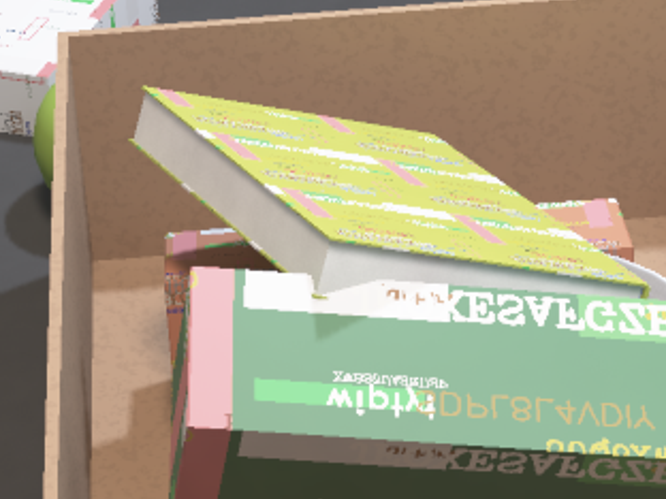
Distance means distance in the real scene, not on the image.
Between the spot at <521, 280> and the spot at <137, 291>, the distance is 1 ft.
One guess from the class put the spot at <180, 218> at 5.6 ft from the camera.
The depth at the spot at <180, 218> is 5.4 ft.
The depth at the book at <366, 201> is 4.6 ft.
